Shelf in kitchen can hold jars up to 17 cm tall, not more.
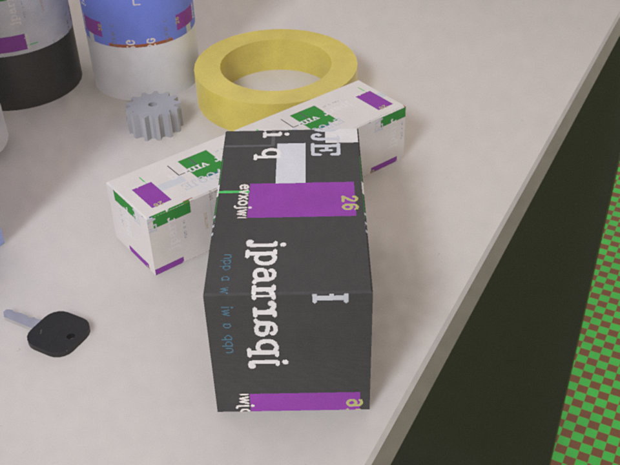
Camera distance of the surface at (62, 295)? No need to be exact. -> about 46 cm
